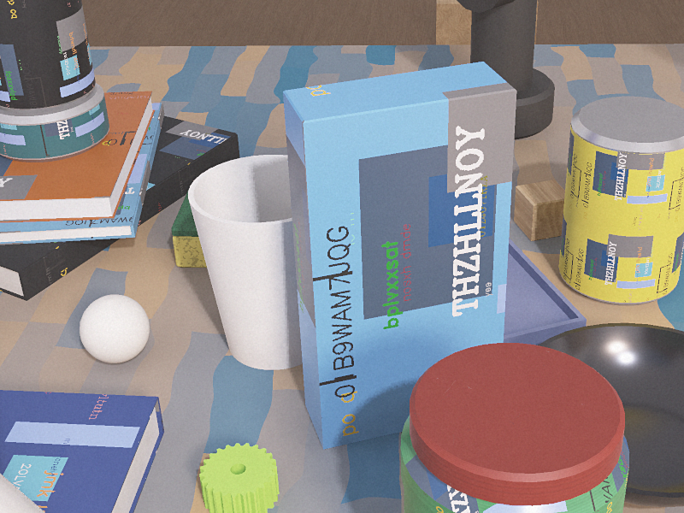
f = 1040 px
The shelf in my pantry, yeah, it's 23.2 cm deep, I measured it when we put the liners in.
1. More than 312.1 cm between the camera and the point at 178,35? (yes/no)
yes
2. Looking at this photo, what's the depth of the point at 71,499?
48.1 cm
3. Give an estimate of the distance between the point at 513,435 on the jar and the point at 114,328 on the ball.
28.8 cm
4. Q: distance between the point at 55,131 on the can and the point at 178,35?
310.4 cm
